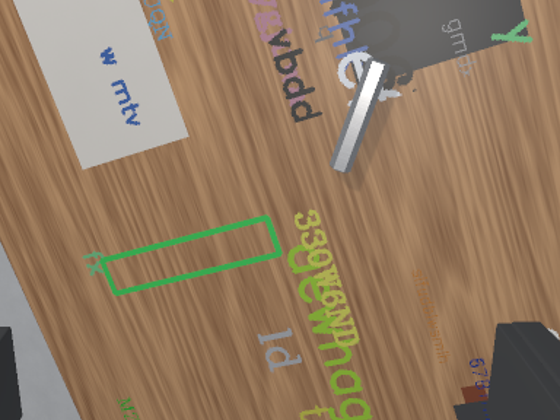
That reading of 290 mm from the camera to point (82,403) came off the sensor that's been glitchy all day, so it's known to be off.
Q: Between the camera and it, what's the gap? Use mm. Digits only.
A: 375
